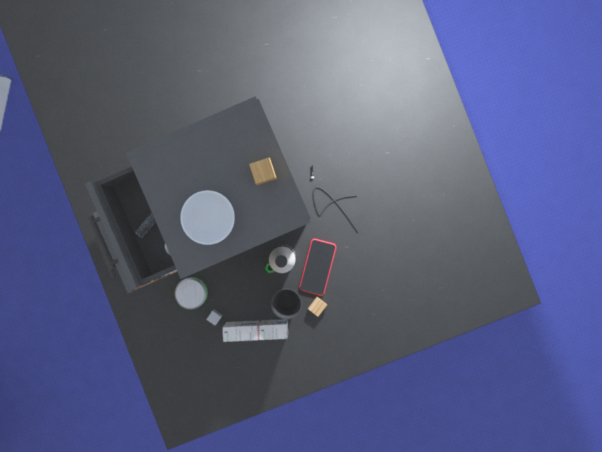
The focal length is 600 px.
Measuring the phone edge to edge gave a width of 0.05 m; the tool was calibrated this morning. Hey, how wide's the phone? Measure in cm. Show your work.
Real size = 5.0 cm (your figure)
So the width is 5.0 cm.
